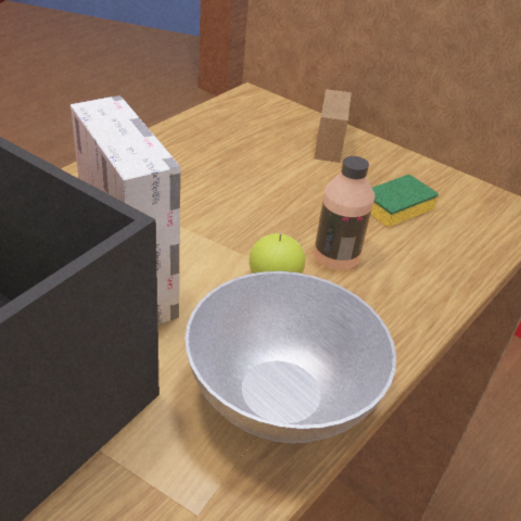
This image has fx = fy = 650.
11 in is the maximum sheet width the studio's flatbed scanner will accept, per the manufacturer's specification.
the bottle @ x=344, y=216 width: 2.2 in
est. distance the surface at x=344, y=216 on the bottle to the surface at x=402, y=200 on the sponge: 6.5 in
